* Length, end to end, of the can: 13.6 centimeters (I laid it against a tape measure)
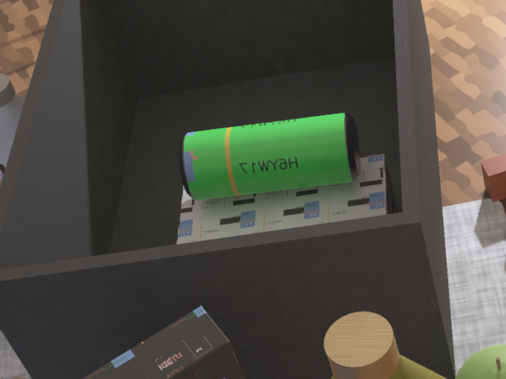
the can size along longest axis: 13.6 centimeters.
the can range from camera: 90 centimeters.
